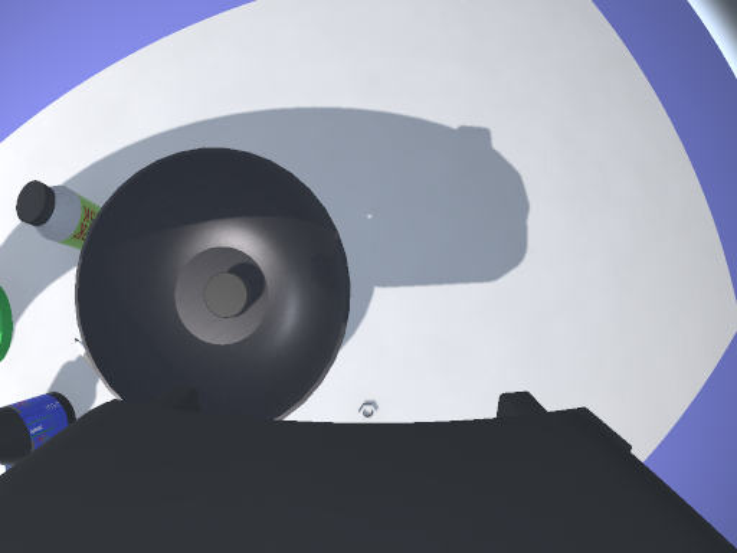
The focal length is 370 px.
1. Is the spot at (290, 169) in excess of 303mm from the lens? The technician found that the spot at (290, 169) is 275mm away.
No.
